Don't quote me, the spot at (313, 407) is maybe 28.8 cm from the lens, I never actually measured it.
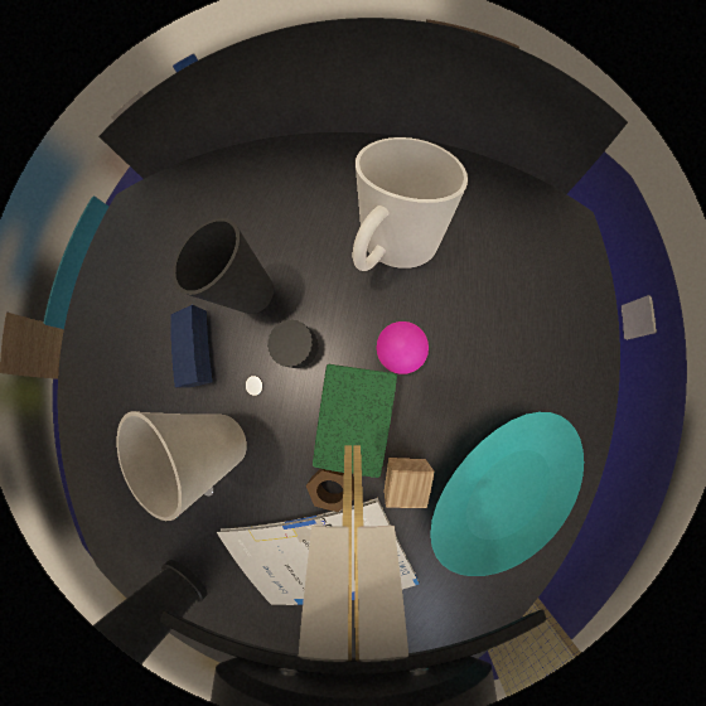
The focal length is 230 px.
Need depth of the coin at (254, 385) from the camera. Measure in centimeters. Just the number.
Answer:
21.4
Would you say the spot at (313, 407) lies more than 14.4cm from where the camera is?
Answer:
Yep.
